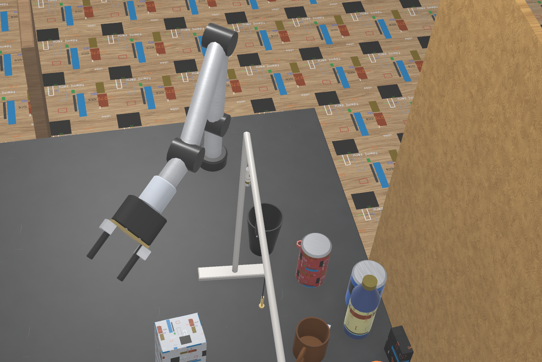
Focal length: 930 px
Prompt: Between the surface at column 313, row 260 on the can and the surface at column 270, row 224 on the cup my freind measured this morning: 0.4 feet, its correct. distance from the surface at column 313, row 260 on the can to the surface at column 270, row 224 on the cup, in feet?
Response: 0.4 feet.

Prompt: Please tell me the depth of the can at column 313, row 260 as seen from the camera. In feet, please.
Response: 4.6 feet.

